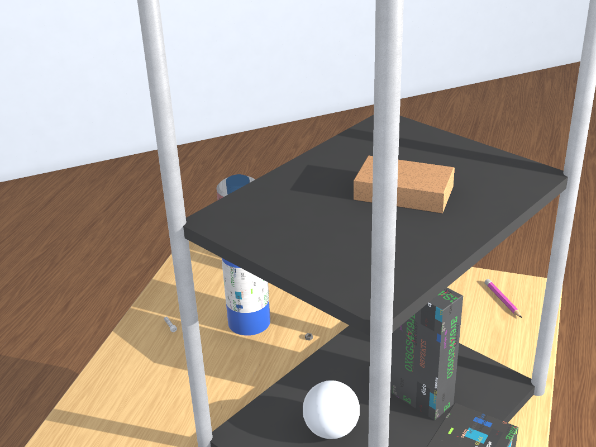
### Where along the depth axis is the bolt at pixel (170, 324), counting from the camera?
Around 1206 mm.

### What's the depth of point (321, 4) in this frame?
Close to 3461 mm.

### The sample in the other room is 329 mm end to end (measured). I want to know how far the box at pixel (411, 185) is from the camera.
The box at pixel (411, 185) sits about 853 mm away.

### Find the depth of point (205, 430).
998 mm or so.

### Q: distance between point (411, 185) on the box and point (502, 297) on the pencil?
About 444 mm.

